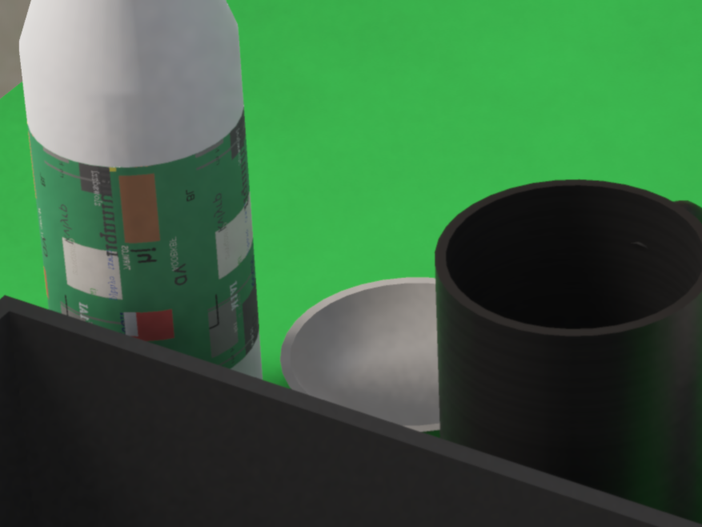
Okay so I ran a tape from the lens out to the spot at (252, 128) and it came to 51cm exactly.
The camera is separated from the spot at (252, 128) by 51cm.
